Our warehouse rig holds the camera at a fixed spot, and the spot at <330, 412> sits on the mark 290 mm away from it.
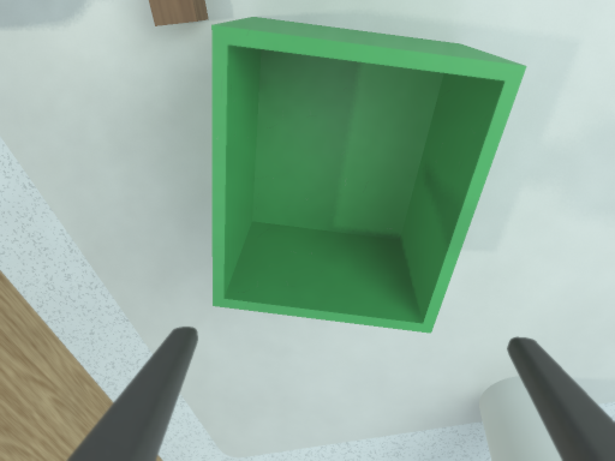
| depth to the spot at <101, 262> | 236 mm |
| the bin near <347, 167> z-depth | 196 mm |
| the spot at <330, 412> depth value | 290 mm |
